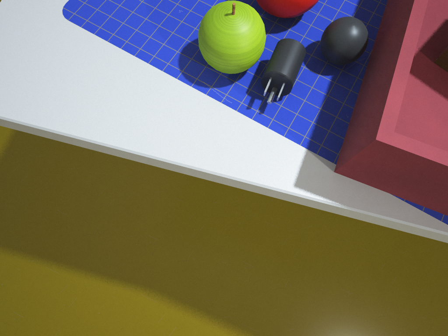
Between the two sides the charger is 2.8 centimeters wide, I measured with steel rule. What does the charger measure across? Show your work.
True size = 2.8 cm, as given
No estimate is needed, so the answer is 2.8 cm.
